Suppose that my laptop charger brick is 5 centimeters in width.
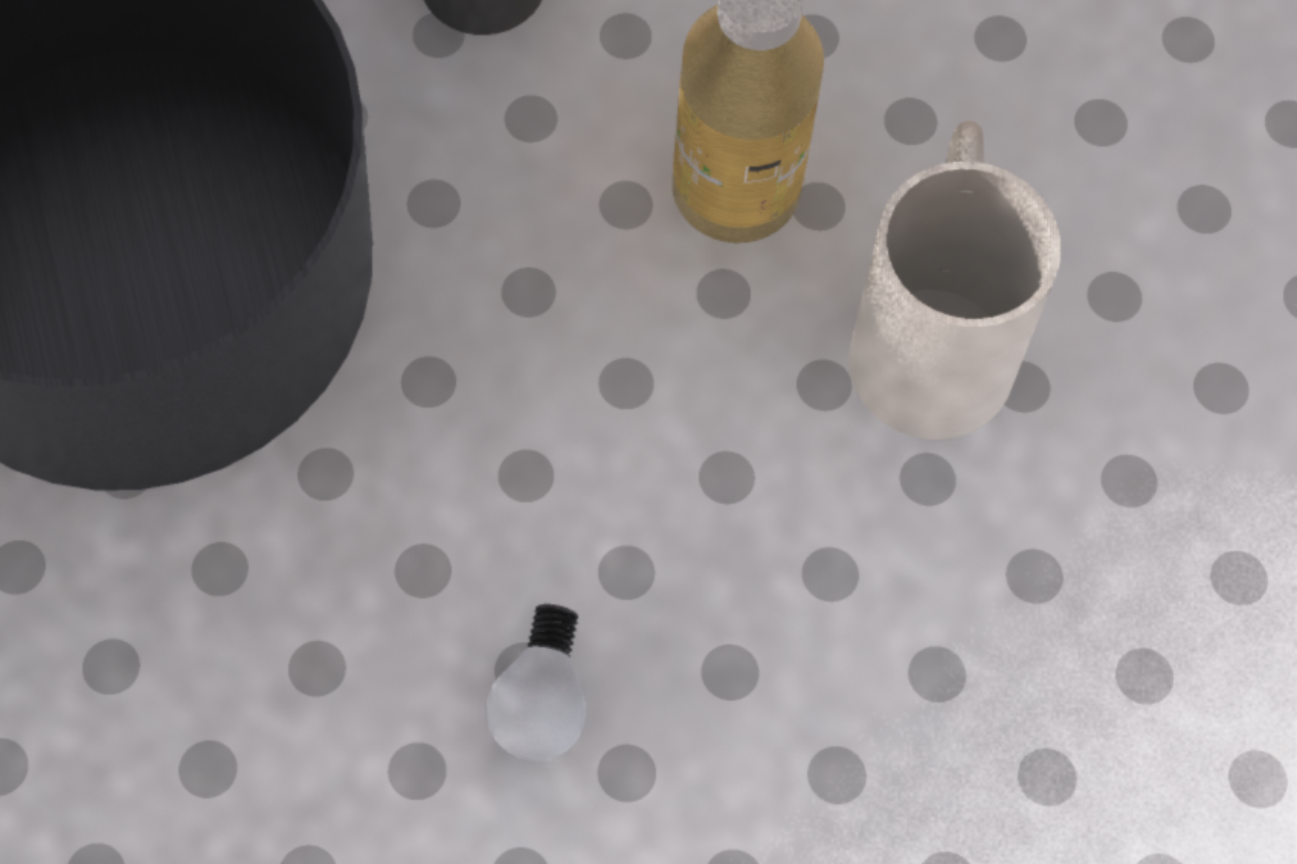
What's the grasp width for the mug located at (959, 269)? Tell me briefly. Width-wise, the mug located at (959, 269) comes in at 6 centimeters.
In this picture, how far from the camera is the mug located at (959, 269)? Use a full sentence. The depth at the mug located at (959, 269) is 110 centimeters.
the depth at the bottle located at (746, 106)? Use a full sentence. The camera sees the bottle located at (746, 106) at a depth of 103 centimeters.
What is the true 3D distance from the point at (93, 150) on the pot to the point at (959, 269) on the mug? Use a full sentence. The 3D distance between the point at (93, 150) on the pot and the point at (959, 269) on the mug comes to 35 centimeters.
